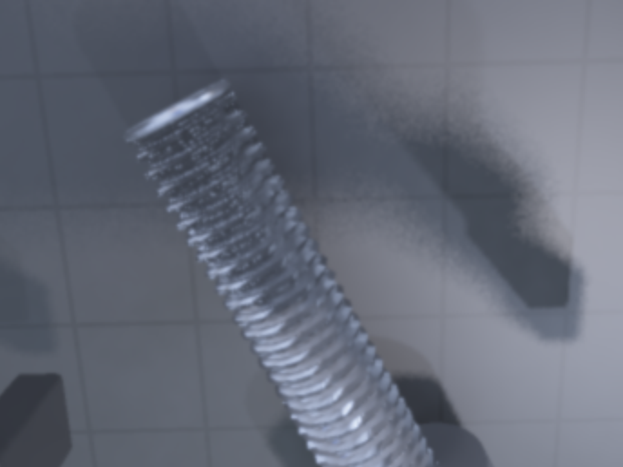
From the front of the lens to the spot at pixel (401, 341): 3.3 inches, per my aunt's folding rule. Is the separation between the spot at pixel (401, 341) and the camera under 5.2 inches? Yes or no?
Yes
